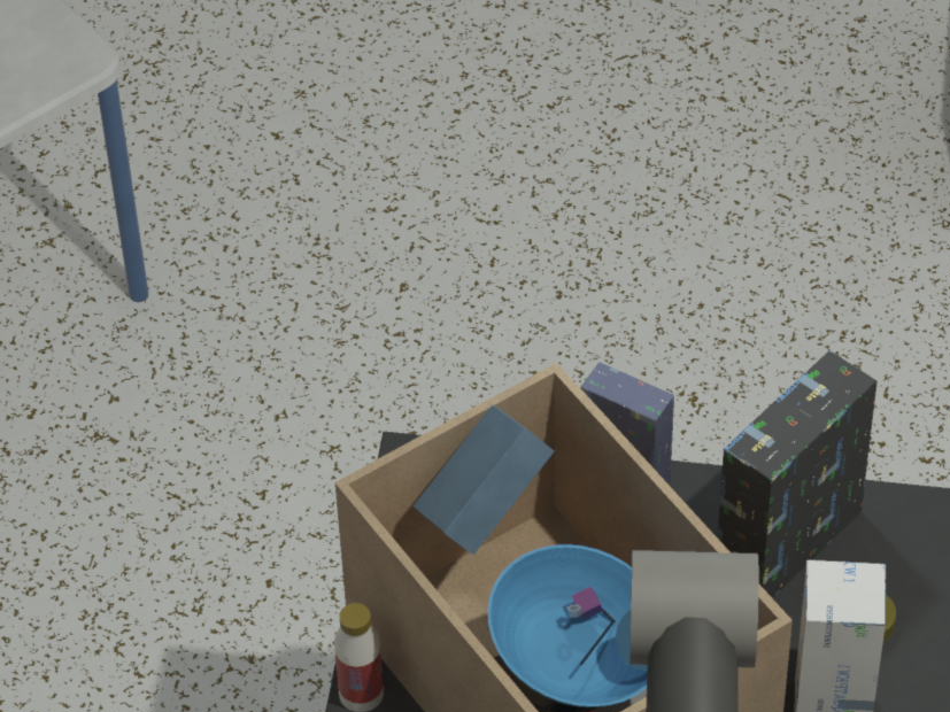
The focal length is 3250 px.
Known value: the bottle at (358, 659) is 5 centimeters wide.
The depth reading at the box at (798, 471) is 374 centimeters.
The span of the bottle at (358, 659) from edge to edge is 5 centimeters.
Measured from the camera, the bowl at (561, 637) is 370 centimeters away.
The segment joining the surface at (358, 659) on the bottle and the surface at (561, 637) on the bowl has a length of 23 centimeters.
